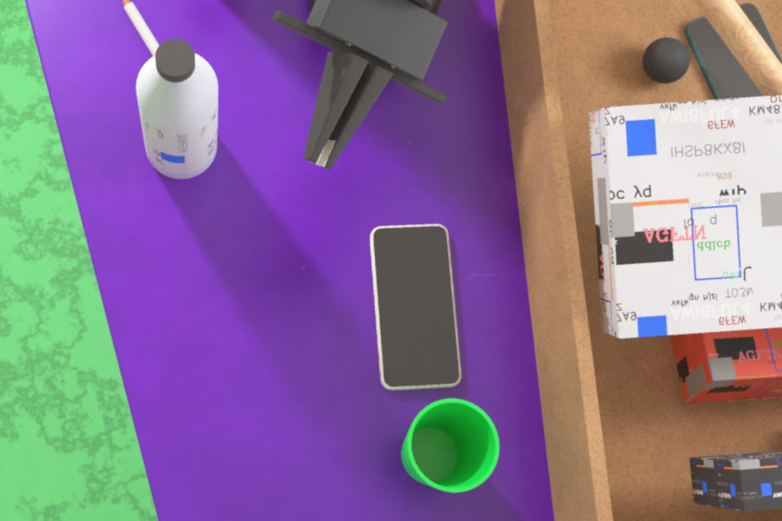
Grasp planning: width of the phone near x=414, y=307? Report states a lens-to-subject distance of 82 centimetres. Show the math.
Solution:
Depth = 82.0 cm (from the question)
Opposite edges: (375, 309), (454, 303)
Span in the image = √((454 − 375)² + (309 − 303)²) = 79 px
Focal length ≈ 1220 px
Physical span = depth × span in the image / focal length = 82.0 × 79 / 1220 = 5.3 cm
